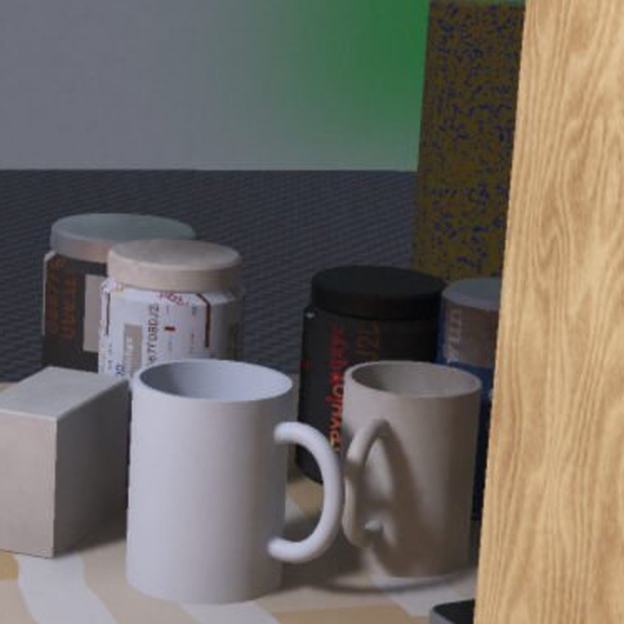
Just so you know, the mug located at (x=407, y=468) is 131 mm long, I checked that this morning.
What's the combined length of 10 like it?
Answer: 1310 mm
